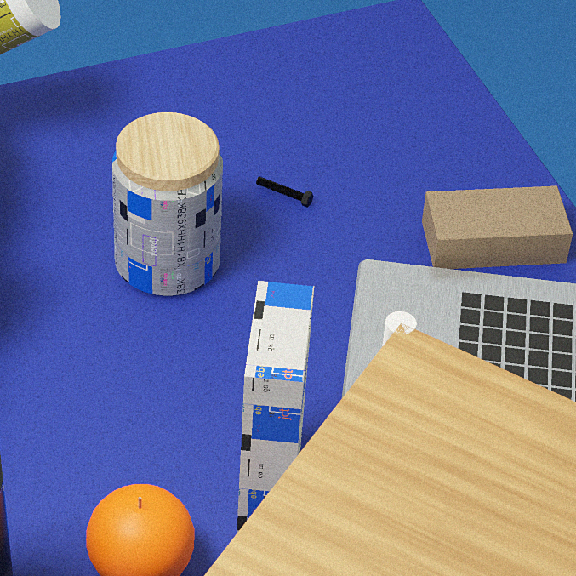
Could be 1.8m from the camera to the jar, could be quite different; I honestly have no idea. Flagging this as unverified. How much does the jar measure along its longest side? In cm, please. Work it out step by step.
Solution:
Depth ≈ 148.8 cm
Opposite edges: (167, 112), (167, 294)
Size in pixels = 294 - 112 = 182 px
Focal length ≈ 1840 px
Real size = depth * size in pixels / focal length = 148.8 * 182 / 1840 = 14.7 cm
